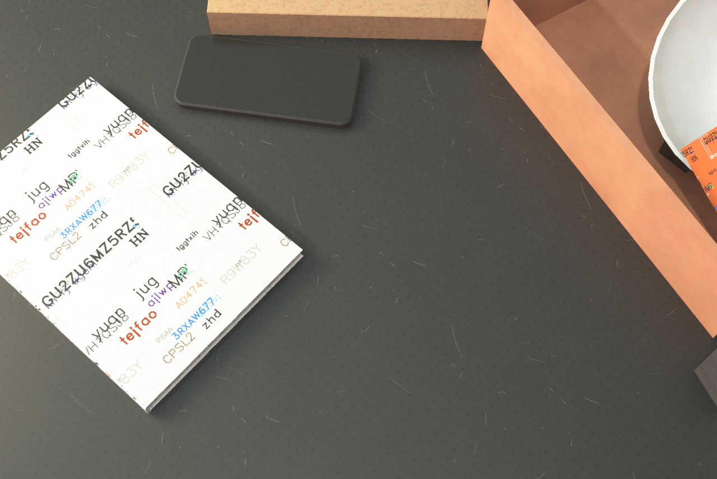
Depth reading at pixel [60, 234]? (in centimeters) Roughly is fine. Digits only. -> 72
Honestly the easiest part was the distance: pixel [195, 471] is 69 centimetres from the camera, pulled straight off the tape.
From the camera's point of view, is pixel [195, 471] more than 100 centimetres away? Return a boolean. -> False
